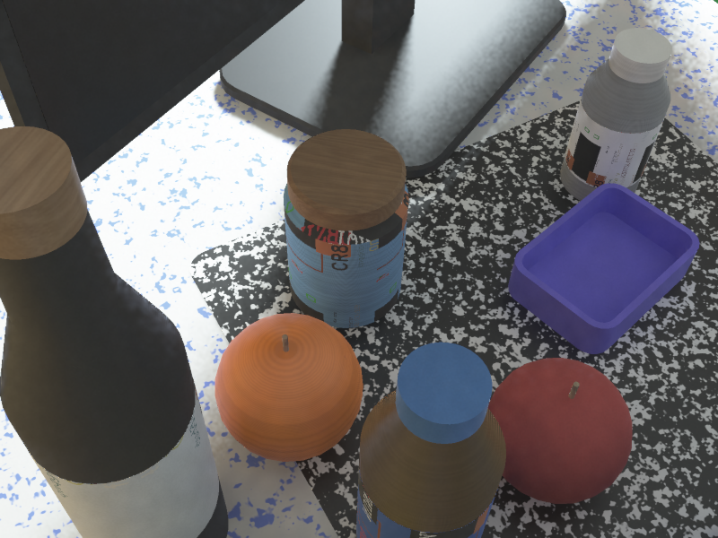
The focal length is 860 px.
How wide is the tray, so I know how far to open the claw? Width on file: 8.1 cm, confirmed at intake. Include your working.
Actual size = 8.1 cm (as stated)
There's nothing to calculate: the width is 8.1 cm.
